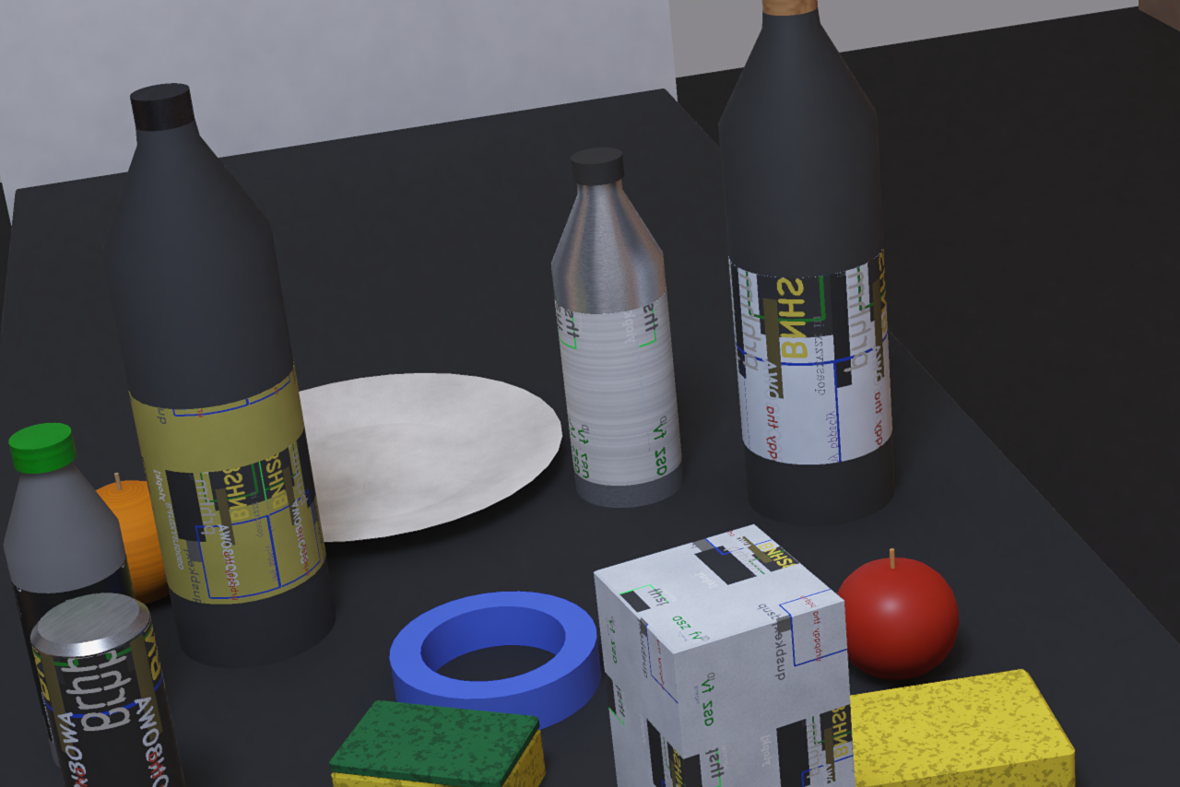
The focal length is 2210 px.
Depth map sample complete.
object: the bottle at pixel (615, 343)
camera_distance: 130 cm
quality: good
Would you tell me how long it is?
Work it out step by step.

Depth: about 130.0 cm (your figure)
Edges: (596, 147), (630, 507)
Apparent span = sqrt((630 - 596)^2 + (507 - 147)^2) = 362 px
Physical span = depth * apparent span / focal length = 130.0 * 362 / 2210 = 21.3 cm
